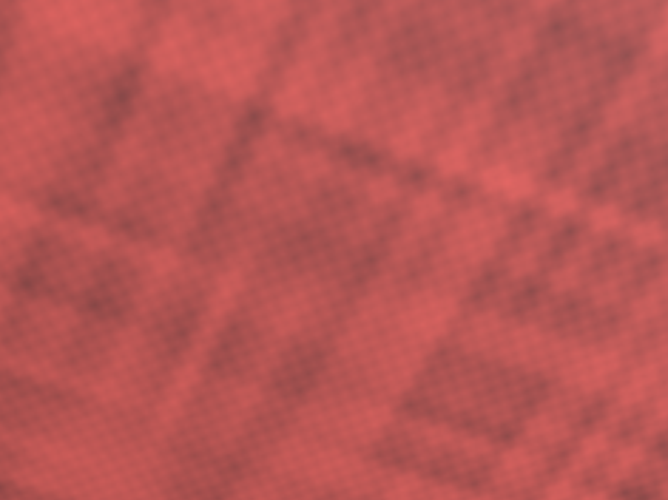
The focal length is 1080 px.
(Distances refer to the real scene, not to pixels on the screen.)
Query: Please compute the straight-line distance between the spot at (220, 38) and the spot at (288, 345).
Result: The Euclidean distance from the spot at (220, 38) to the spot at (288, 345) measures 3 centimetres.
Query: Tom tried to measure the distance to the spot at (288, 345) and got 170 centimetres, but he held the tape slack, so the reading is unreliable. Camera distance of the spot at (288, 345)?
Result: The distance from the camera to the spot at (288, 345) is 12 centimetres.
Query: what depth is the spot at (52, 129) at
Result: The spot at (52, 129) has a depth from the camera of 10 centimetres.
